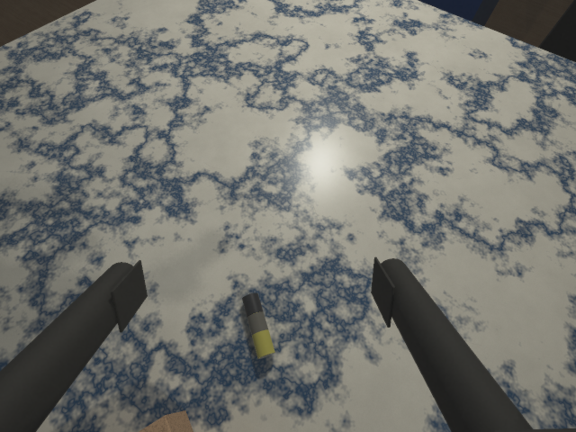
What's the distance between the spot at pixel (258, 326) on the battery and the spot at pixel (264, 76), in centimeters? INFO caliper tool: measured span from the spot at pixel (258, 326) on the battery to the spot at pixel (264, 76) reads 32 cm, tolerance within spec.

32 cm

